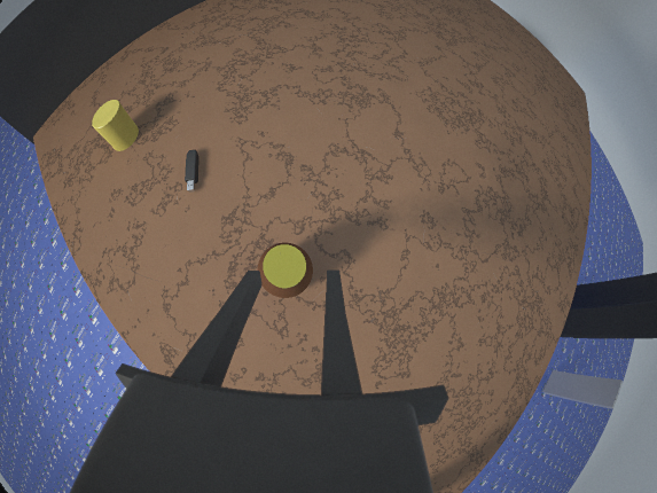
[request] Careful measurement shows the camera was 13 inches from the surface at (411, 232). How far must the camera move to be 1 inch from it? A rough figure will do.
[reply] 12 inches.
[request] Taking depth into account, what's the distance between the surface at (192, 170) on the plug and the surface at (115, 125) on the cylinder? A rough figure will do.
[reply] 6 inches.
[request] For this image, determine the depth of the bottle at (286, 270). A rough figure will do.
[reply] 8 inches.
